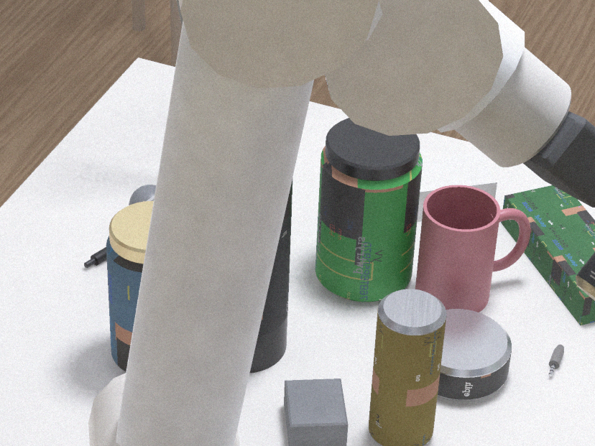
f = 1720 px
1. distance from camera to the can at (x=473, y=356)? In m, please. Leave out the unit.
1.43
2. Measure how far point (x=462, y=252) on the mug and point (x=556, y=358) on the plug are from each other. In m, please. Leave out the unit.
0.12
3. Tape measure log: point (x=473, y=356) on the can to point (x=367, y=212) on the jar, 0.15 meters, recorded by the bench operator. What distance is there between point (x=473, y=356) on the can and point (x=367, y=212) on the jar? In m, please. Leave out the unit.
0.15
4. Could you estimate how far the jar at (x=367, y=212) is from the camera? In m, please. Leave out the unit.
1.45
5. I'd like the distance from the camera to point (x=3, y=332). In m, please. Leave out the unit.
1.47
